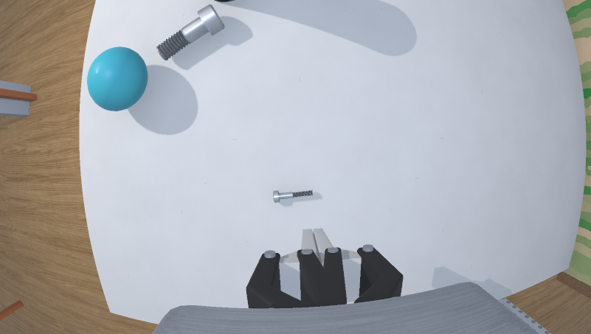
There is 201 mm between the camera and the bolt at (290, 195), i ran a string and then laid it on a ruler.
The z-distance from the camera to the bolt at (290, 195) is 201 mm.
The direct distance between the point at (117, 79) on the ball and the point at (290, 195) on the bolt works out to 162 mm.
